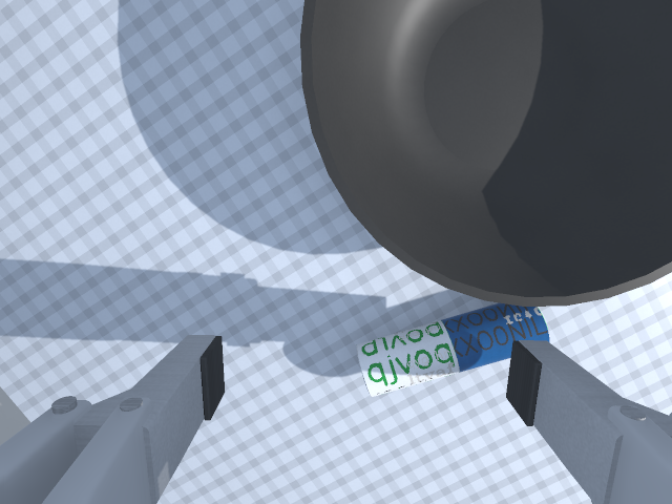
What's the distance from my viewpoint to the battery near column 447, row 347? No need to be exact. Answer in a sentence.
The battery near column 447, row 347 sits about 5 in away.

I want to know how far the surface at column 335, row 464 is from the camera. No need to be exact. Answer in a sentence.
It's roughly 7 in from the lens.

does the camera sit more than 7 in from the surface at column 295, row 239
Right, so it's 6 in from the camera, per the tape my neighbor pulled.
No.

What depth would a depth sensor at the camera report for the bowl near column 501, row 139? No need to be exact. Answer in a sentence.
That's 5 in.

